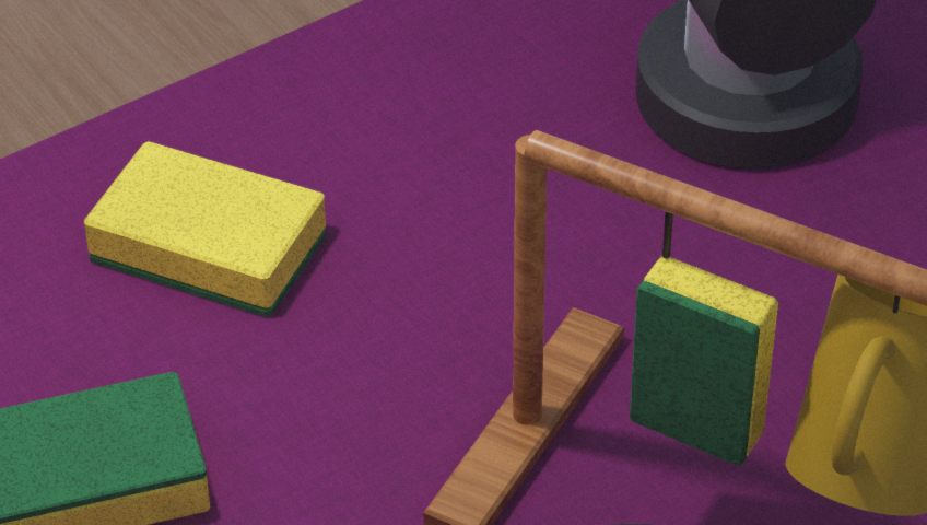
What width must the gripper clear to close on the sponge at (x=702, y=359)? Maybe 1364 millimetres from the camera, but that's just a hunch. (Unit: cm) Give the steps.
Depth ≈ 120.4 cm
Endpoints: (633, 353), (770, 368)
Size in the image = √((770 - 633)² + (368 - 353)²) = 138 px
Focal length ≈ 2620 px
Real size = depth × size in the image / focal length = 120.4 × 138 / 2620 = 6.3 cm
